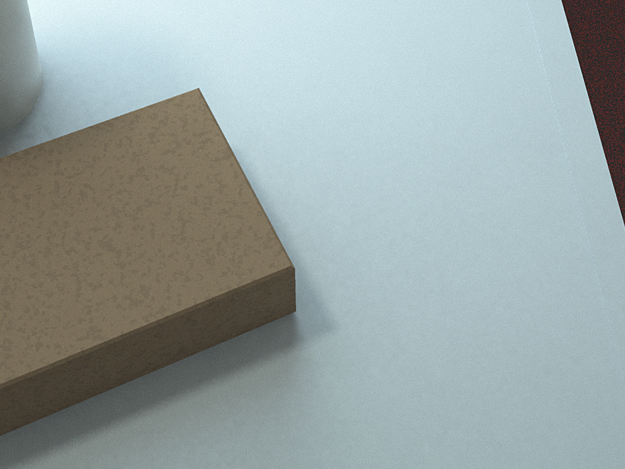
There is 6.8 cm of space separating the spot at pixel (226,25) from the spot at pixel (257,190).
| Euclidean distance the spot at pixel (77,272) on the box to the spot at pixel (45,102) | 8.4 cm |
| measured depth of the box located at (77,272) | 24.4 cm |
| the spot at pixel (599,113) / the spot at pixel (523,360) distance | 191 cm |
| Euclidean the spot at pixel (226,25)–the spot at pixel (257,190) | 6.8 cm |
